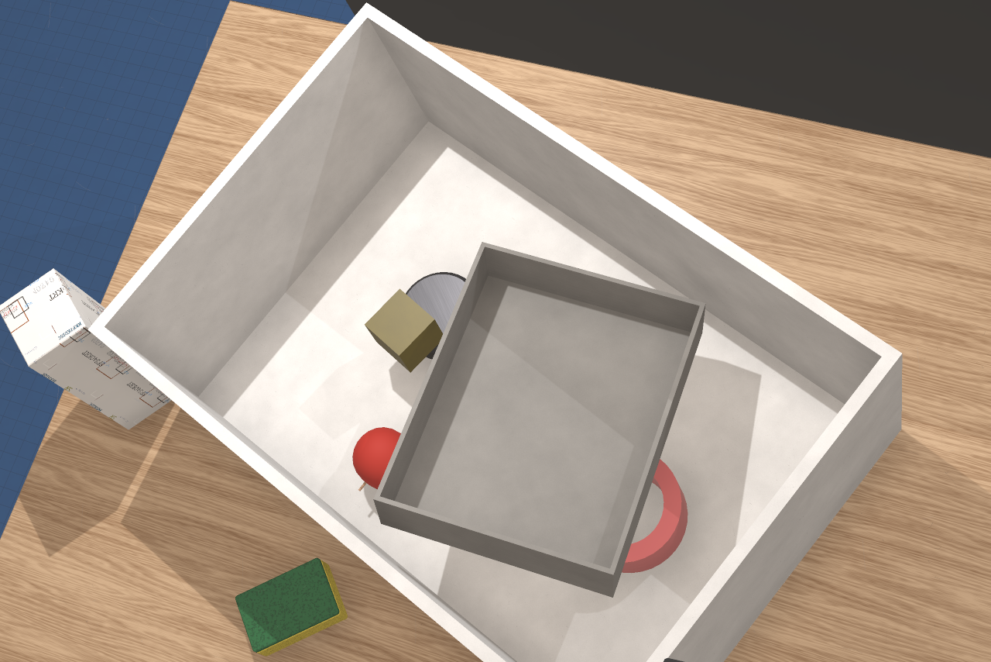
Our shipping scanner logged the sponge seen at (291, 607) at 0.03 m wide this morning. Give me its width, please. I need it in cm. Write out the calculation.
True size = 3.0 cm (your figure)
There's nothing to calculate: the width is 3.0 cm.
